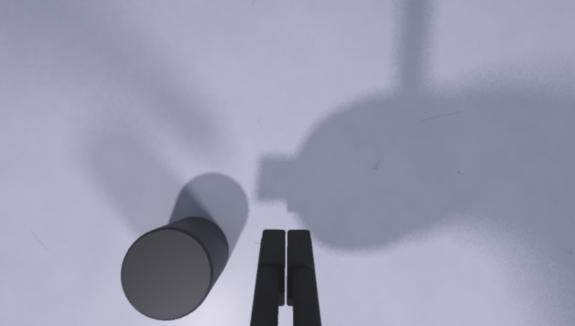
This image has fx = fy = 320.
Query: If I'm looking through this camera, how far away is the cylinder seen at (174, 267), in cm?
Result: The cylinder seen at (174, 267) sits about 15.1 cm away.
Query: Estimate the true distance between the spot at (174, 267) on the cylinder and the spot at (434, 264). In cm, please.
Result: About 15.8 cm, straight-line.
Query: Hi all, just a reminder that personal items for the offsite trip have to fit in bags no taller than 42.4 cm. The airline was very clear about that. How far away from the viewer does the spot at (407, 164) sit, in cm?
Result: 20.9 cm, roughly.
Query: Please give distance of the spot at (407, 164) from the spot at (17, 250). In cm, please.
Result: Estimated: 25.1 cm.
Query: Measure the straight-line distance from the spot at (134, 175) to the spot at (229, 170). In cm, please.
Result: Somewhere around 6 cm.
